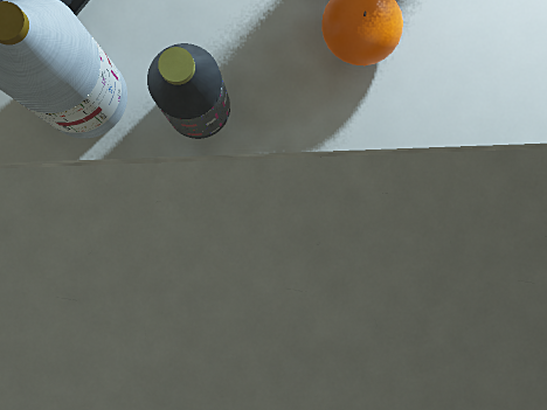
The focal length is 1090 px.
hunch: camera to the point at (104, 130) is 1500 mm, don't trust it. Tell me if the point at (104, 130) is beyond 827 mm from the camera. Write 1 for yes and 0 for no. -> 1
